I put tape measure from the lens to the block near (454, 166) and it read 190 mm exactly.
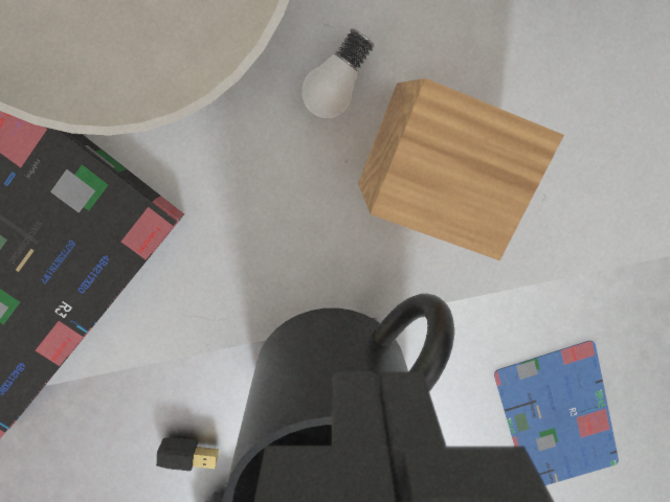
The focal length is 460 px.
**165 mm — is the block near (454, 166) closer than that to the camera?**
nope

